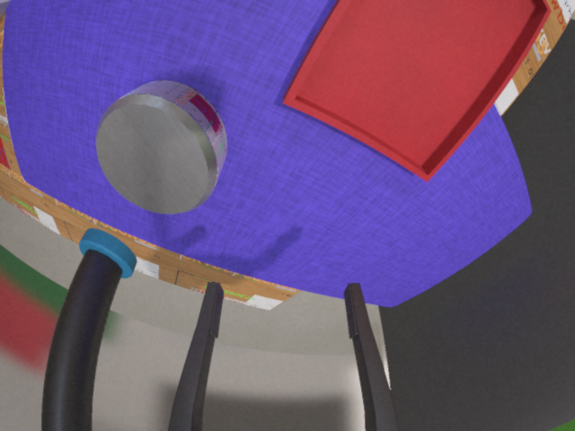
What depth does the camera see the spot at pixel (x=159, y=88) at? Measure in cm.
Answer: 8.9
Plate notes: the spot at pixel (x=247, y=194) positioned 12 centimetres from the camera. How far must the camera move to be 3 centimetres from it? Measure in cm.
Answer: 9
